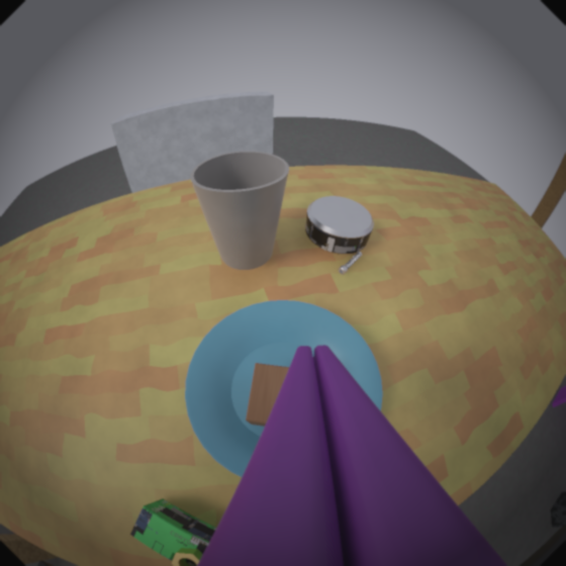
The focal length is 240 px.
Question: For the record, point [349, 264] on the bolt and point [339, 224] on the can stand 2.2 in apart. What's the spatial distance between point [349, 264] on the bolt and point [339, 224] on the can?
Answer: 2.2 in

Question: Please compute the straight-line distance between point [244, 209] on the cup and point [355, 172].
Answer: ~16.5 in

